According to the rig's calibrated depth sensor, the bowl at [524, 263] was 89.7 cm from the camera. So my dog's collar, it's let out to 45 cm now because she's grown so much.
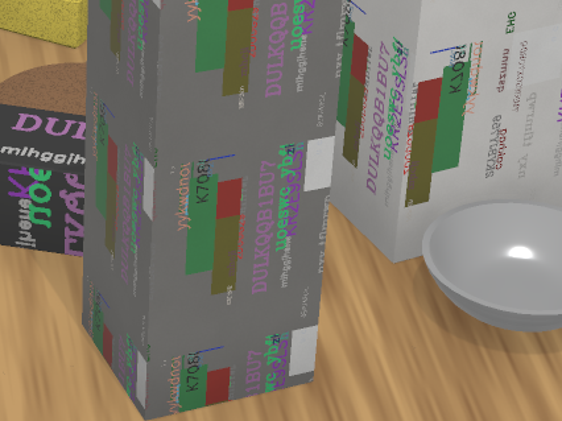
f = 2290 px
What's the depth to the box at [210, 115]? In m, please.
0.747 meters.

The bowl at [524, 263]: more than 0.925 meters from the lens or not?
No.

